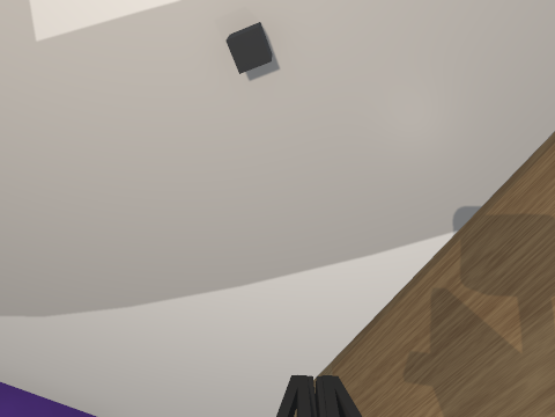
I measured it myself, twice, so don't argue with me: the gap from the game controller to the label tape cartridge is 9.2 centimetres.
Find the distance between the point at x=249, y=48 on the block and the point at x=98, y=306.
36.1 centimetres
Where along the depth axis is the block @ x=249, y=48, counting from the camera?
34.8 centimetres
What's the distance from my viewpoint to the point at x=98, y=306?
52.9 centimetres
